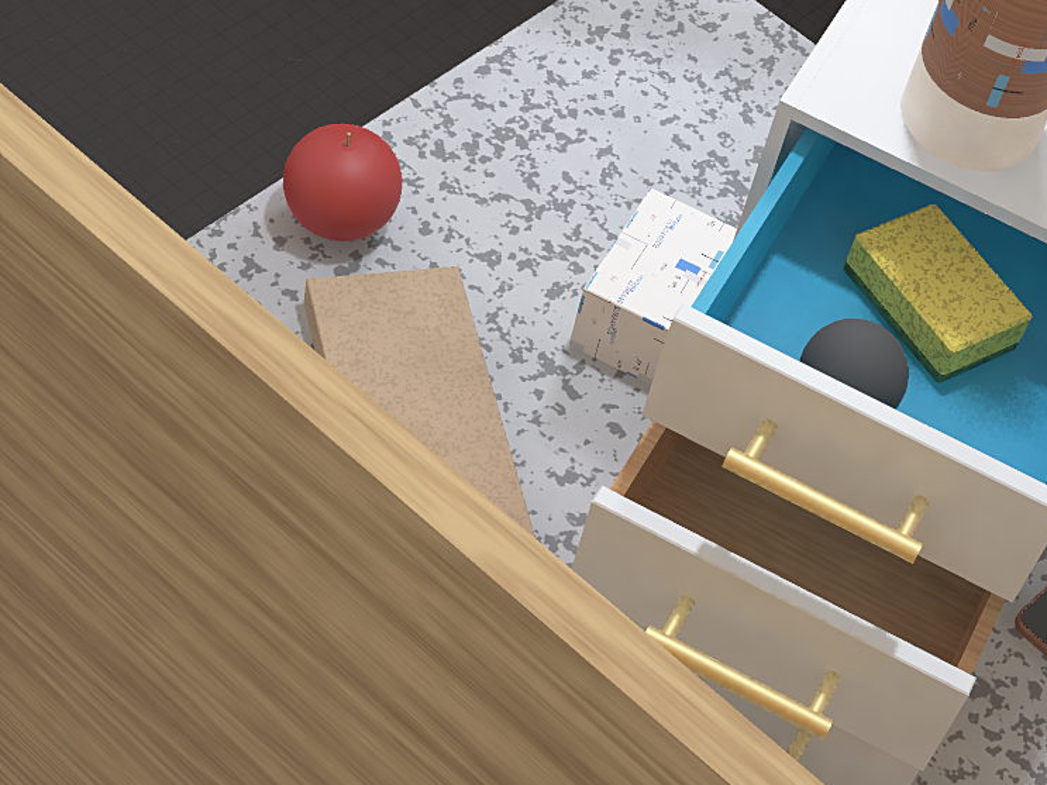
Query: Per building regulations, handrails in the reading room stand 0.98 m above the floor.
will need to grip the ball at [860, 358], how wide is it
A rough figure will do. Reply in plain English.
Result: Somewhere near 0.05 m.
